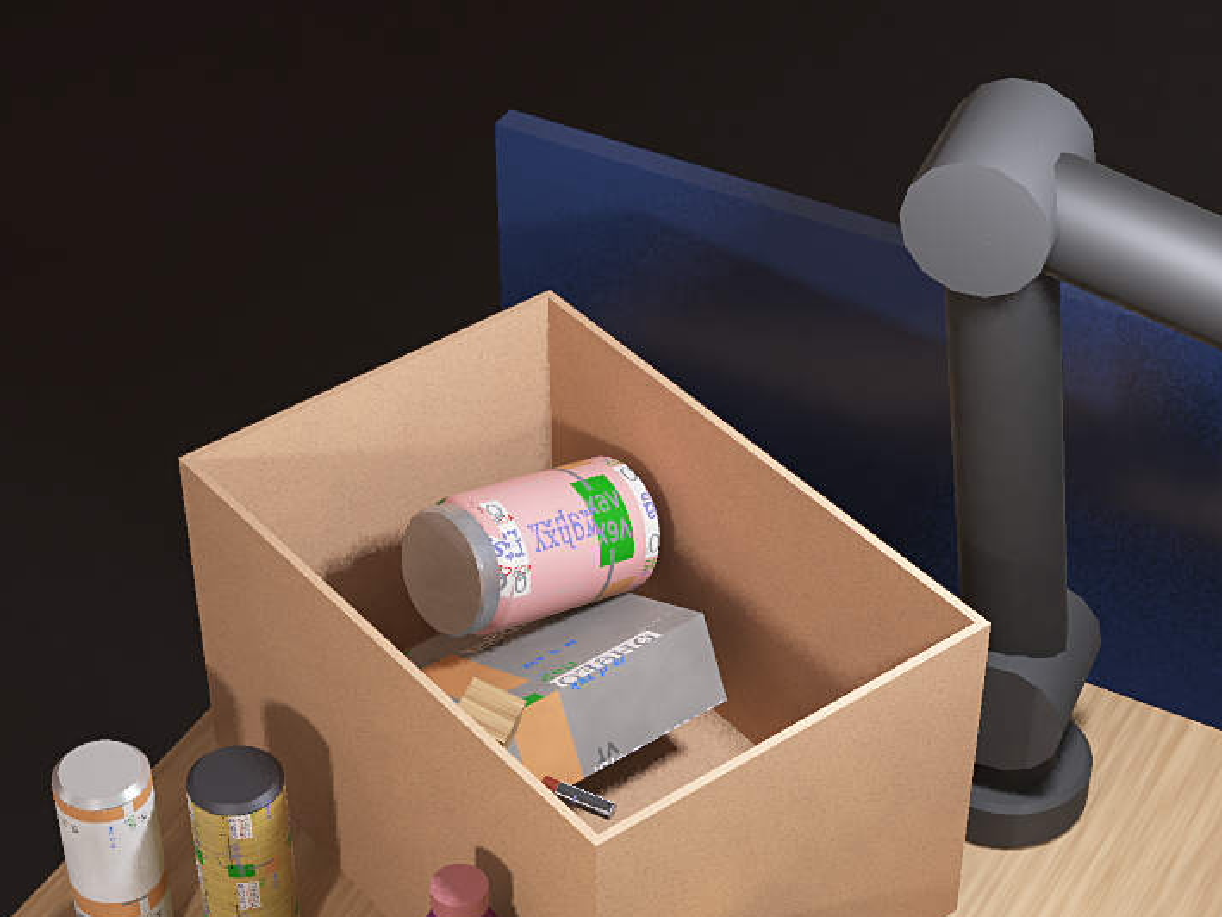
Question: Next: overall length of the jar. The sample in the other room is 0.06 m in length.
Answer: Looks like 0.15 m.

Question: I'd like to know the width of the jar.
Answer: It measures about 0.08 m.

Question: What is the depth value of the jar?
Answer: It's about 1.63 m away.

